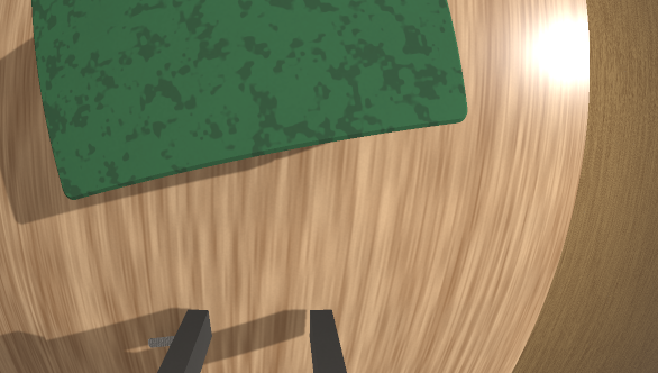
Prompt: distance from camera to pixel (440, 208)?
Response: 11.2 centimetres.

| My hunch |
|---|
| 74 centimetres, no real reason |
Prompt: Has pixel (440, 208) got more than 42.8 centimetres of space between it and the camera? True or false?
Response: False.

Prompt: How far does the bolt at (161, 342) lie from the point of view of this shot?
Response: 10.4 centimetres.

